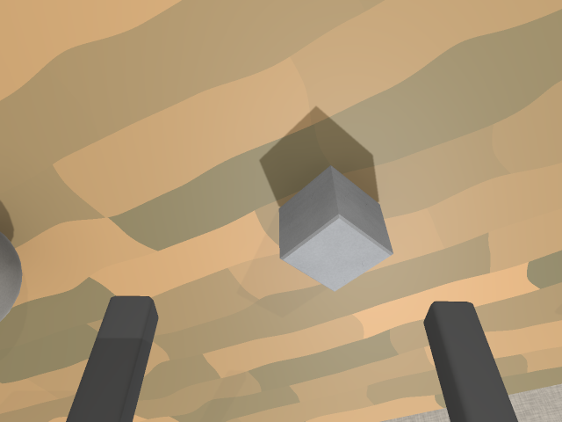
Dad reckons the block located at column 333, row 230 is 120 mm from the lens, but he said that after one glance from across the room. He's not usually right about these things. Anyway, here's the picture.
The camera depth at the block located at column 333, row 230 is 165 mm.
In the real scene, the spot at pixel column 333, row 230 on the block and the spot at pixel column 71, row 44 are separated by 114 mm, point to point.
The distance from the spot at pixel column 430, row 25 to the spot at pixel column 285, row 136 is 65 mm.
